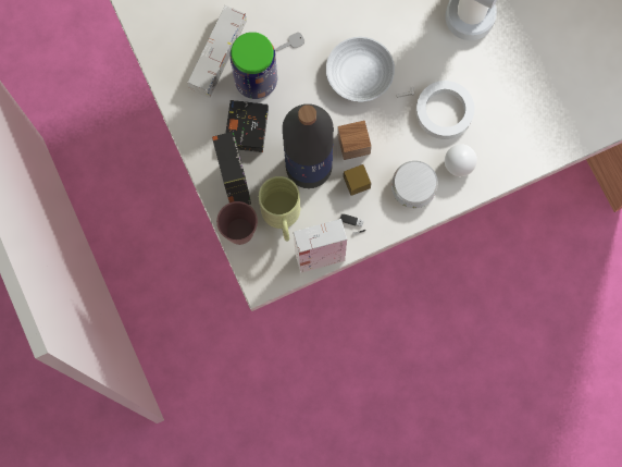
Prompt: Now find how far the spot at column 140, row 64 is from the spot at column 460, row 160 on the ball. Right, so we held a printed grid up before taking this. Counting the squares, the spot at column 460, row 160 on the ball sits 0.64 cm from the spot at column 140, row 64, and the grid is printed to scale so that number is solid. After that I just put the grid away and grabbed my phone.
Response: About 0.64 meters, going by the photo. Is 0.64 cm a typo?

